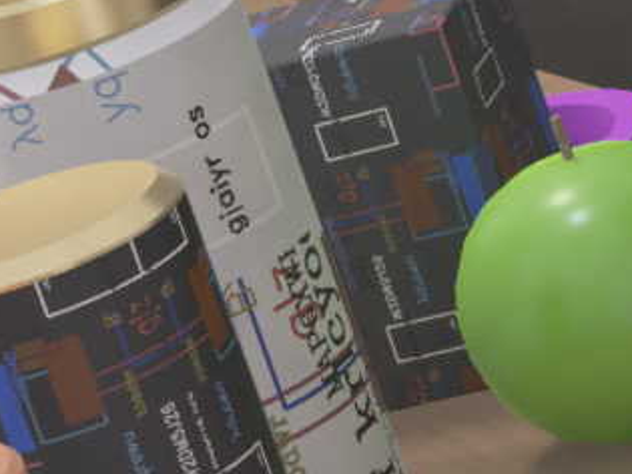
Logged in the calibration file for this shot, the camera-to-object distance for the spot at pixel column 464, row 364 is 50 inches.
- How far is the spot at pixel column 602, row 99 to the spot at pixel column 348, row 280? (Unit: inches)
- Around 6 inches
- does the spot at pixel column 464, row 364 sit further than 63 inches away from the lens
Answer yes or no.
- No
